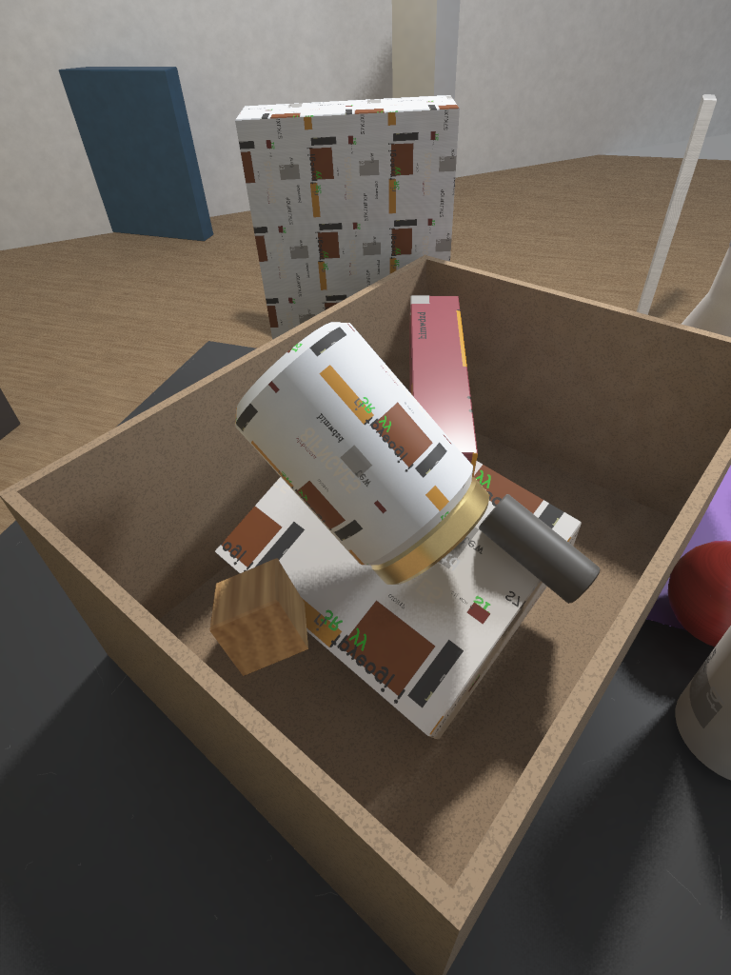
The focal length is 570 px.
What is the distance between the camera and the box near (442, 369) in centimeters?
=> It's about 40 centimetres away.
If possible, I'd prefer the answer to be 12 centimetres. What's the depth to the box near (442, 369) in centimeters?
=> Close to 40 centimetres.
